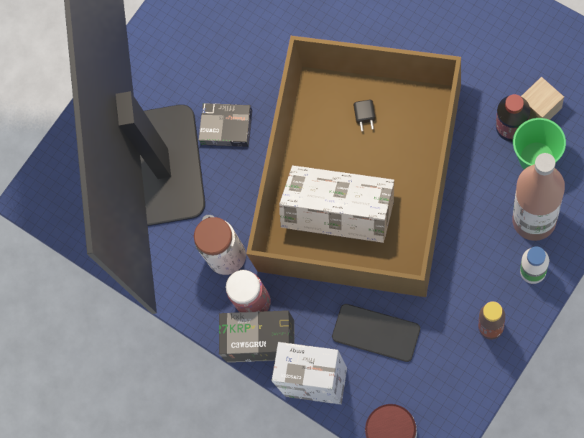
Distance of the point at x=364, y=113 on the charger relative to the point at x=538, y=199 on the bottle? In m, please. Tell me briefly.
It's about 0.41 m.
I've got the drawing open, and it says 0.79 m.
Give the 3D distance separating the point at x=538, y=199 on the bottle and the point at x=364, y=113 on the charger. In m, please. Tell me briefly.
0.79 m
